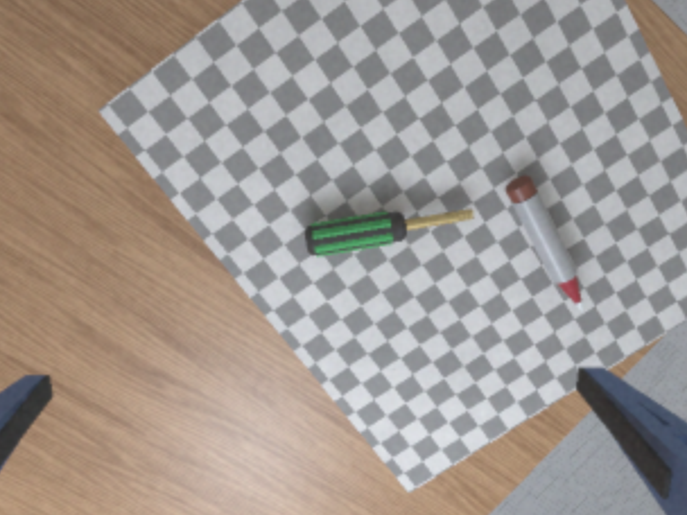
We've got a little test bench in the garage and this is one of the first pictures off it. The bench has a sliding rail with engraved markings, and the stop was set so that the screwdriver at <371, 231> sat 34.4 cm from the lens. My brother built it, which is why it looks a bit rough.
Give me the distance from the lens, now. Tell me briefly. 34.4 cm, as you mentioned.
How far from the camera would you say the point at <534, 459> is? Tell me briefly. 42.2 cm from the camera.
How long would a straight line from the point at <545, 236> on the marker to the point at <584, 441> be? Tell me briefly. 82.9 cm
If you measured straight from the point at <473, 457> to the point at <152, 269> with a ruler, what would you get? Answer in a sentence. It comes to 22.8 cm.
